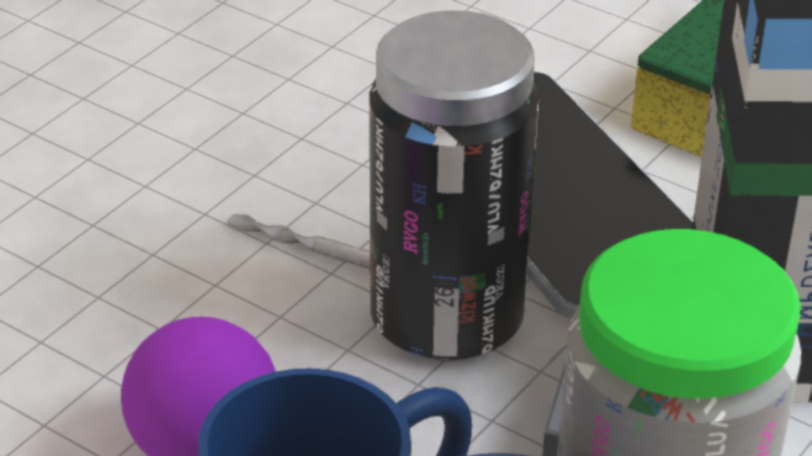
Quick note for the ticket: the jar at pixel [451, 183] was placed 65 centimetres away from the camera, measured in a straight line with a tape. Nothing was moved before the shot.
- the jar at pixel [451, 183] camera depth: 65 centimetres
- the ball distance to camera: 63 centimetres
